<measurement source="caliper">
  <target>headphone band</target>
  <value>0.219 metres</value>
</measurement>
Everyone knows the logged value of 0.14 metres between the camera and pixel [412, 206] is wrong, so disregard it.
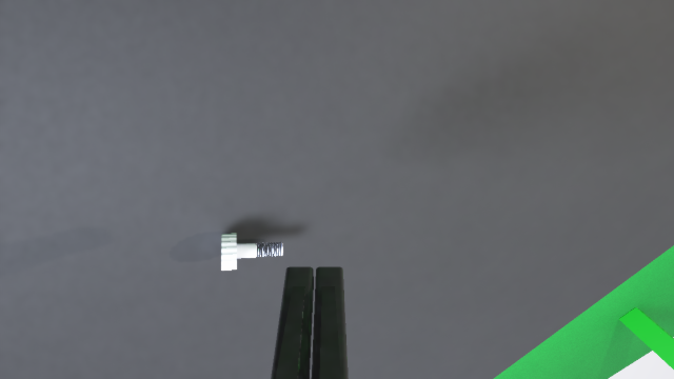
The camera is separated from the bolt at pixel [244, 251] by 0.171 metres.
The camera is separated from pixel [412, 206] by 0.203 metres.
